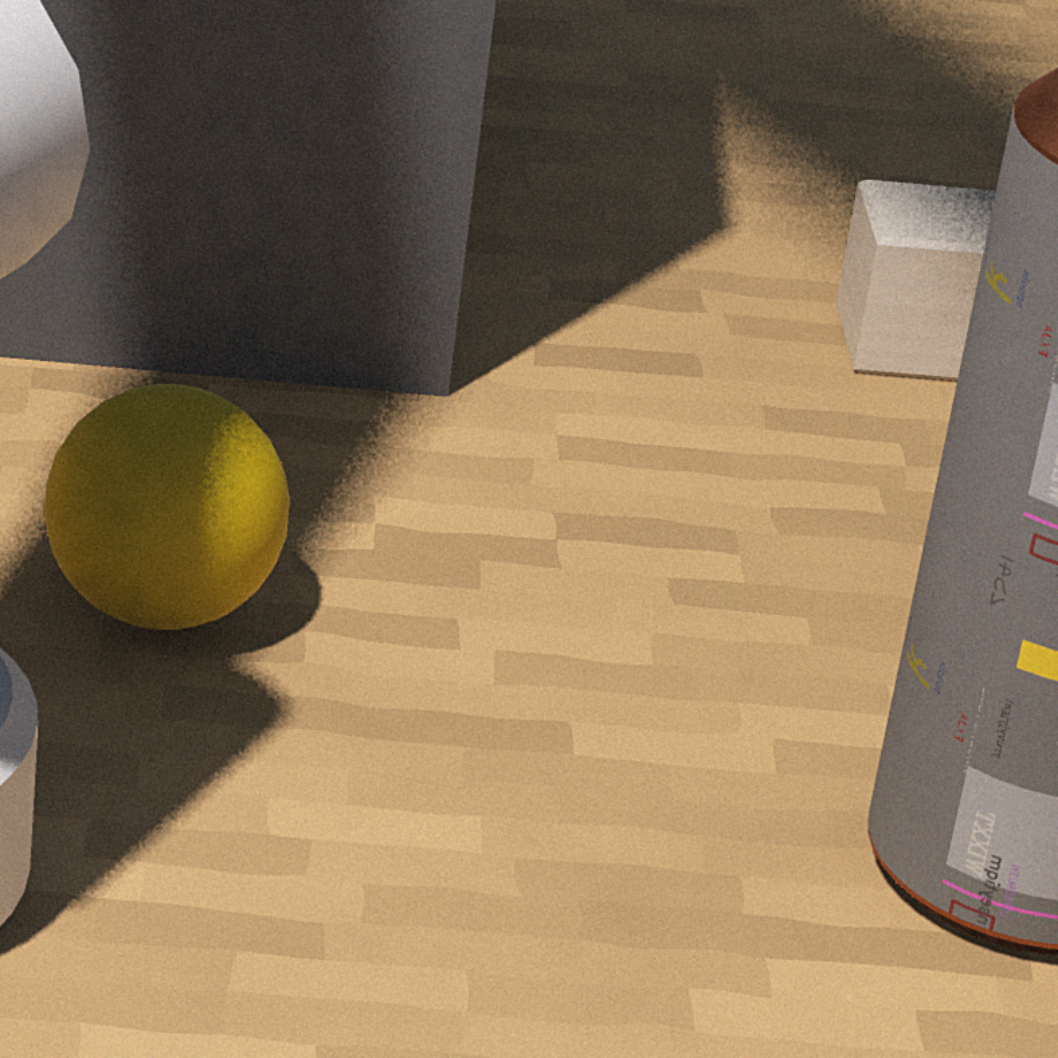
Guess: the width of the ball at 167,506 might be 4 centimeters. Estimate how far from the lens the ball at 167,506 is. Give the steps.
Physical span ≈ 4.2 cm
Endpoints: (44, 506), (287, 506)
Span in the image = 287 - 44 = 243 px
Focal length ≈ 3370 px
Distance = focal length × physical span / span in the image = 3370 × 4.2 / 243 = 58.2 cm
